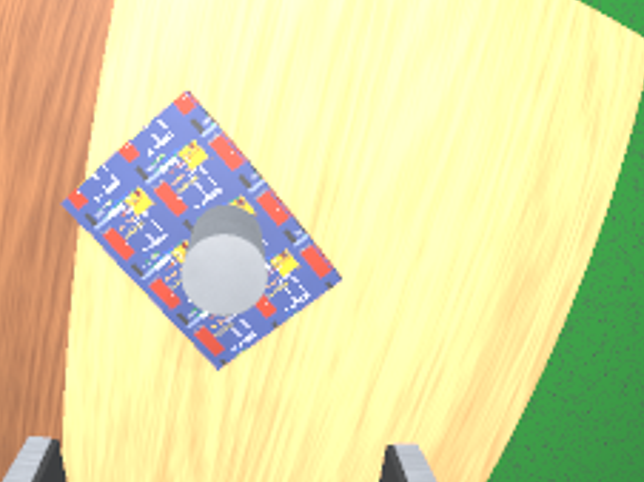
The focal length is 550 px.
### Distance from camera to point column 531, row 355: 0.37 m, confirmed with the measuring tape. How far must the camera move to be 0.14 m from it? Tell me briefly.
Going by the figure you gave, it's 0.23 m.

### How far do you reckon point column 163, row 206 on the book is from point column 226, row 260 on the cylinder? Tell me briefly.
It comes to 0.074 m.

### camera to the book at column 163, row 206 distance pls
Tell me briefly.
The depth is 0.297 m.

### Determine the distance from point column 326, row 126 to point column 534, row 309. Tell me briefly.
Straight line: 0.185 m.

